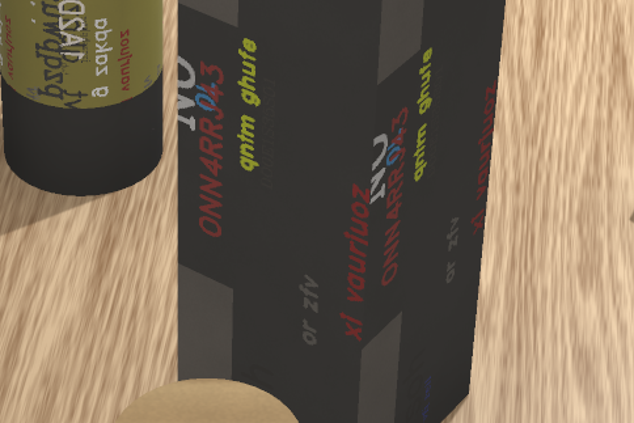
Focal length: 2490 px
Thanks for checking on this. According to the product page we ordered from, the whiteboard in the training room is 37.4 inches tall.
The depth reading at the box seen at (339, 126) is 28 inches.
